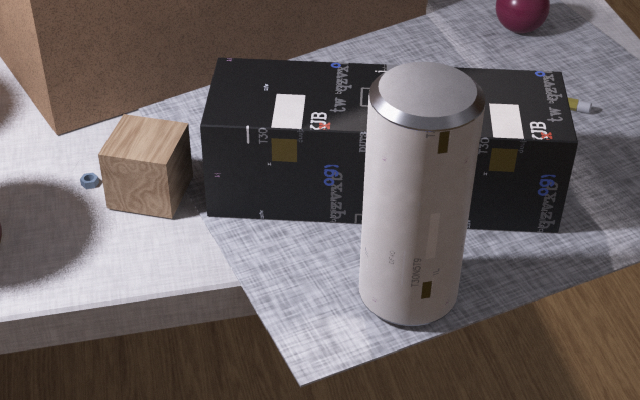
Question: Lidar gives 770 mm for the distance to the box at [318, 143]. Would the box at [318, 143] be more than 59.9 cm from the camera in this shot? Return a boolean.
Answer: true

